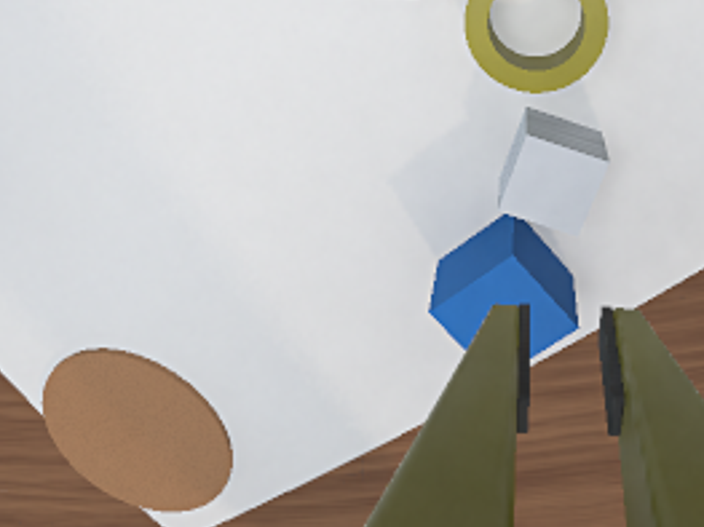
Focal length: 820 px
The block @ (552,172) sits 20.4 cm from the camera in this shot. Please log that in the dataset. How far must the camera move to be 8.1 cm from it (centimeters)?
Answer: 12.3 cm
